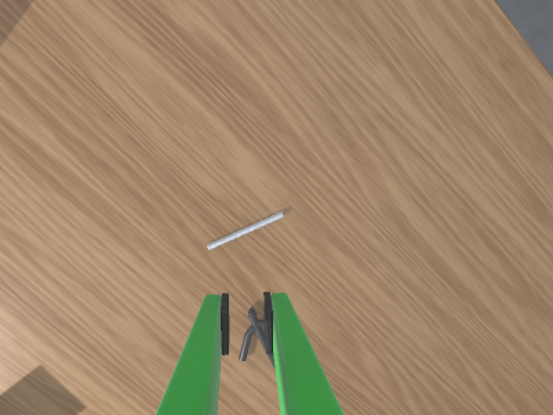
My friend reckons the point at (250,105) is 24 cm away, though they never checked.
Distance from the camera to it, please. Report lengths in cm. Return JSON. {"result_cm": 31.8}
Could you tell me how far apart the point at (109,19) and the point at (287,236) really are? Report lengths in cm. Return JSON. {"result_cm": 17.4}
